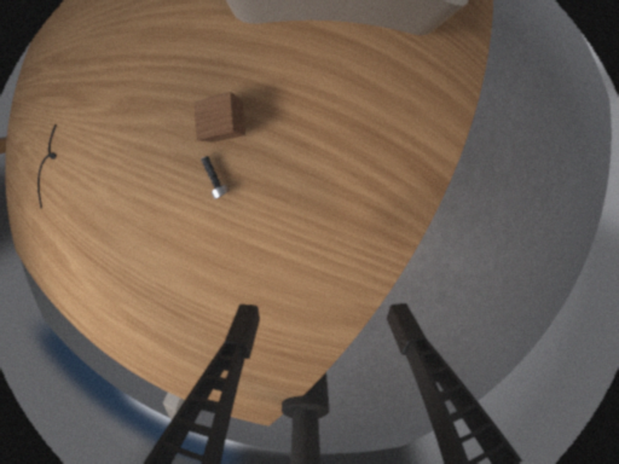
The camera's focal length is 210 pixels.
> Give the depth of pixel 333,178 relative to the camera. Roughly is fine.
~17 centimetres
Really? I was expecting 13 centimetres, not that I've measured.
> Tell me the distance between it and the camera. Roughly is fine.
~17 centimetres
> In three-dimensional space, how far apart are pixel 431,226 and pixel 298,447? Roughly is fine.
~100 centimetres
